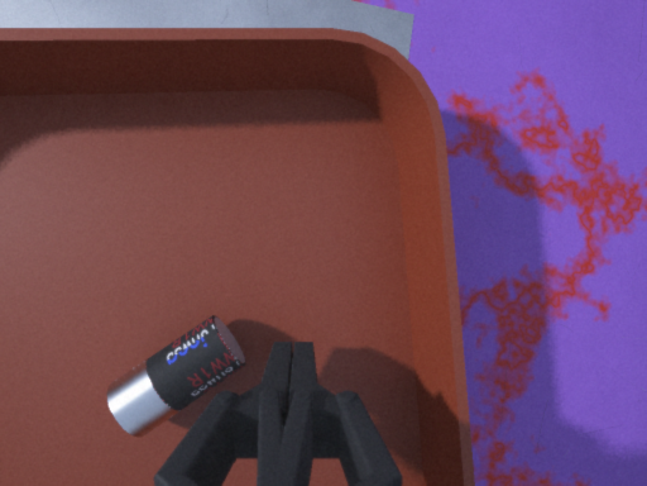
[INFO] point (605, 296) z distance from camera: 217 mm
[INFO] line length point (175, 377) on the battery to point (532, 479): 186 mm
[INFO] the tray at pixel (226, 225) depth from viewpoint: 190 mm
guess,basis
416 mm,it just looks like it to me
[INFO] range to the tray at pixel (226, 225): 190 mm
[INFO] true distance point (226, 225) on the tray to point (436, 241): 95 mm
